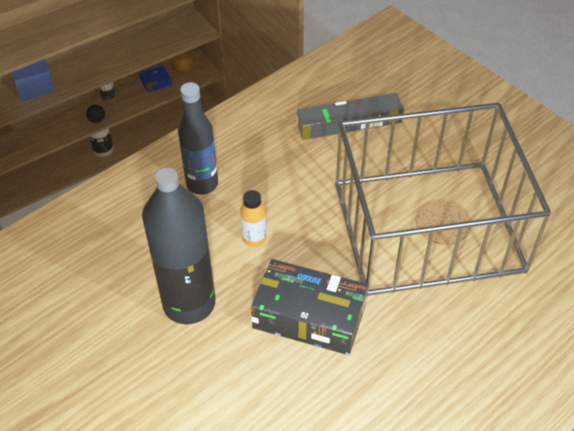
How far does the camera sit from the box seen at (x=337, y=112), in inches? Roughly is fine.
roughly 62 inches
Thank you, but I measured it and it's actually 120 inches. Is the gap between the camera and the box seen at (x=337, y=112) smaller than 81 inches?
no
